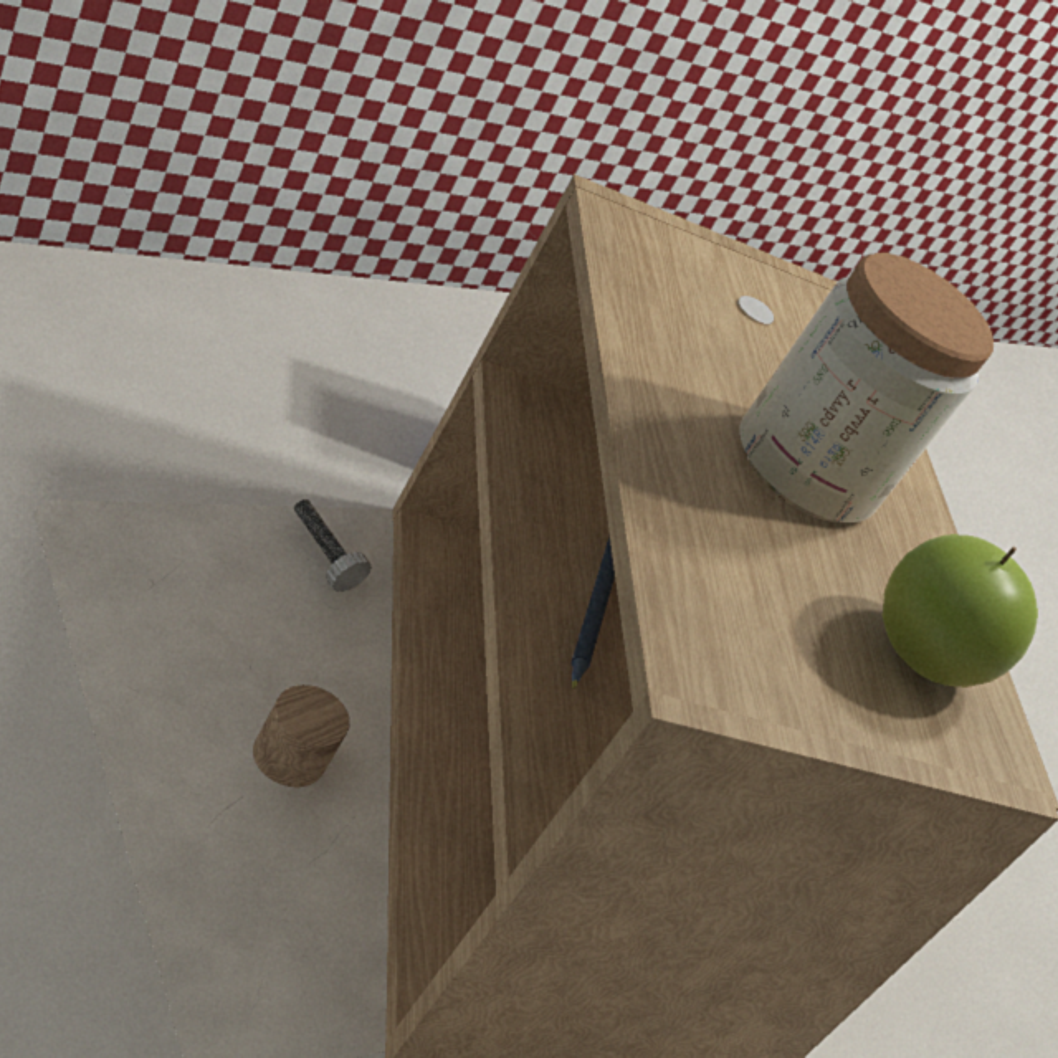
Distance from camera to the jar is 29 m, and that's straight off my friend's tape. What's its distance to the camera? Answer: About 28.6 in, going by the photo. Is 29 m a typo?
